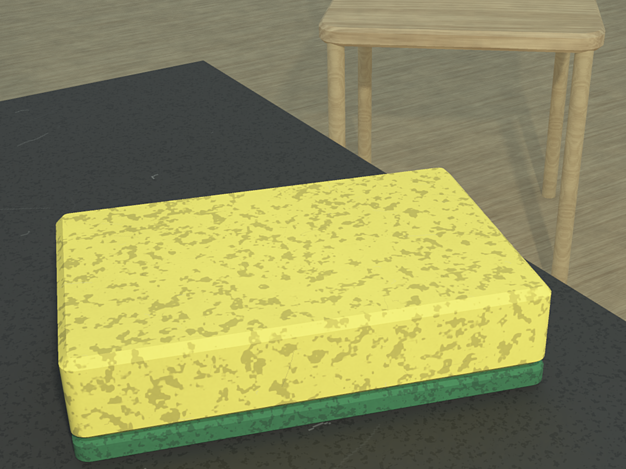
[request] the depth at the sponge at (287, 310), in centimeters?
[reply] 22.2
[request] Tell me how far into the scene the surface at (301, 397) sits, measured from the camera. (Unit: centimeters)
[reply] 22.5
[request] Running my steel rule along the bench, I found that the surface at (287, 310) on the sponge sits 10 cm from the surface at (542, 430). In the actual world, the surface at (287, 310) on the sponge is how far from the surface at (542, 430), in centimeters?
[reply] 10
